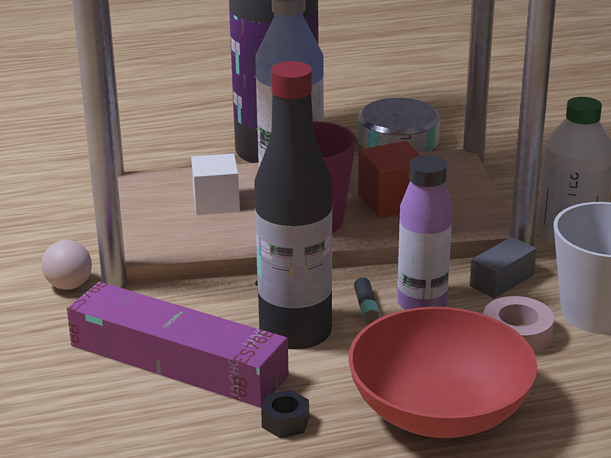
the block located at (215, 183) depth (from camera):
118 centimetres
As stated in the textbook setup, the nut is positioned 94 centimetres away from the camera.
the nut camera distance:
94 centimetres
